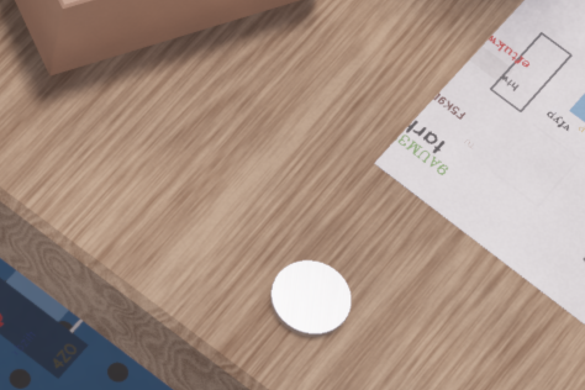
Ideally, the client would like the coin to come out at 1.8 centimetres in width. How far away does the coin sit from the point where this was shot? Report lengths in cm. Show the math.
Actual size ≈ 1.8 cm
Edges: (274, 280), (346, 316)
Apparent size = √((346 - 274)² + (316 - 280)²) = 80 px
Focal length ≈ 2410 px
Depth = focal length × actual size / apparent size = 2410 × 1.8 / 80 = 54.2 cm
